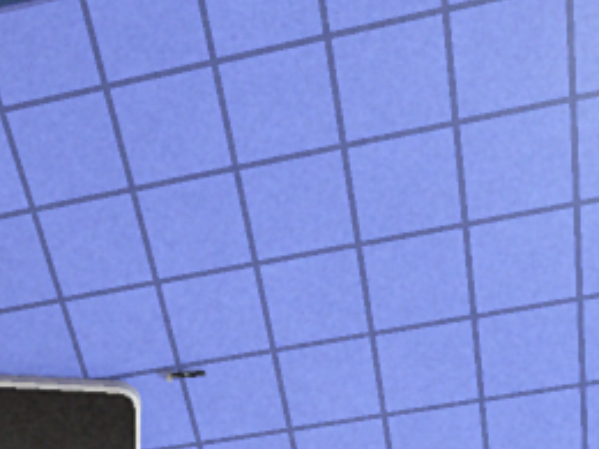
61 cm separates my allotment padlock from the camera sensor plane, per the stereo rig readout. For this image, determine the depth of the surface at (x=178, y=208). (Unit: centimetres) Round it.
31 cm

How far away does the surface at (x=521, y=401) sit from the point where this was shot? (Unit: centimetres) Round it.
36 cm

